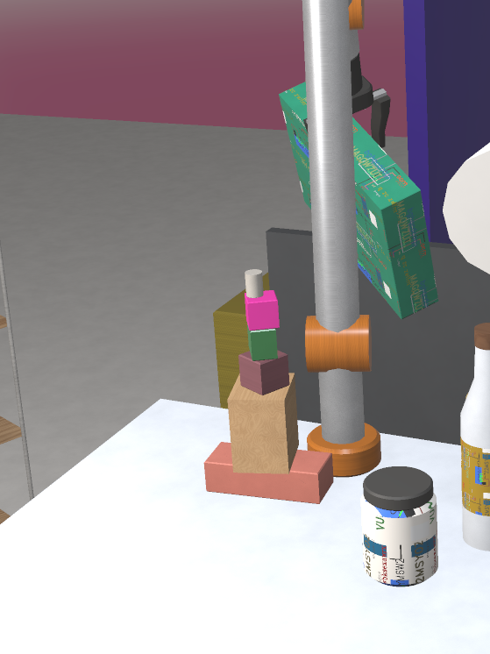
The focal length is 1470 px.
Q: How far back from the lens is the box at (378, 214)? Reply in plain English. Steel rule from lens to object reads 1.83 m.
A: According to the information above, 1.83 m.
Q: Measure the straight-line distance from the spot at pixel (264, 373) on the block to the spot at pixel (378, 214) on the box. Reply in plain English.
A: I get 0.35 m.
